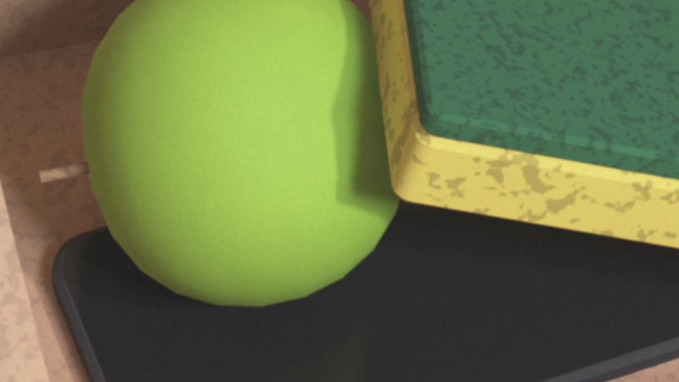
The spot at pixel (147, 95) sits 0.6 metres from the camera.
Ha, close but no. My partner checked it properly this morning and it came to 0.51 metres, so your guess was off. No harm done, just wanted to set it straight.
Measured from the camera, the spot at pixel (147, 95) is 0.51 metres away.
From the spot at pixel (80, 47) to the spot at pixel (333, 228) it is 0.09 metres.
